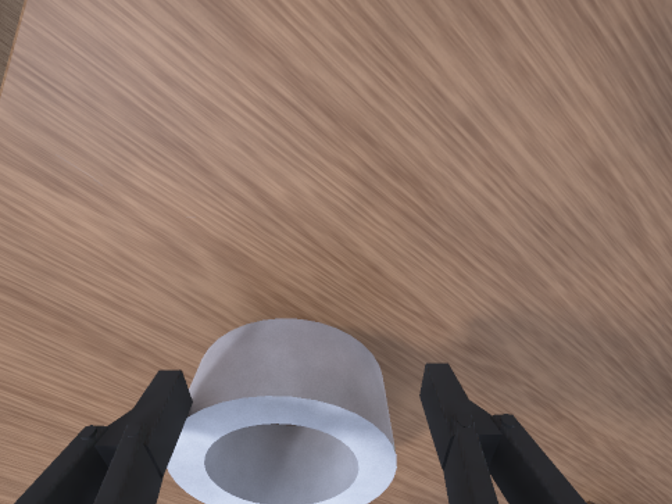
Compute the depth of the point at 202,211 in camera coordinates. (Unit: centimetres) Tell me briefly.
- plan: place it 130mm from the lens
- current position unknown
It's 14.4 centimeters away.
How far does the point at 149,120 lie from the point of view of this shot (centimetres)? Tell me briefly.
The depth is 12.6 centimeters.
